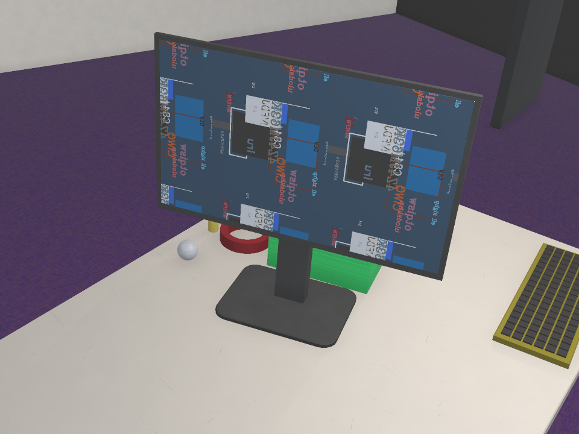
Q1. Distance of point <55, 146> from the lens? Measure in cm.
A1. ~356.8 cm

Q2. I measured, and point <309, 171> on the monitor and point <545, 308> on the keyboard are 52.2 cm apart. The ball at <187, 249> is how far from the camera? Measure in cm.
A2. ~142.6 cm

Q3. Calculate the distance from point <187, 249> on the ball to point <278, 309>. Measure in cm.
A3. ~22.2 cm

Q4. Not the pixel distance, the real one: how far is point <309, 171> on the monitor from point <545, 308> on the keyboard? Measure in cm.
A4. 52.2 cm

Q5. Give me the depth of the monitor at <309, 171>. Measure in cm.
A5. ~120.3 cm

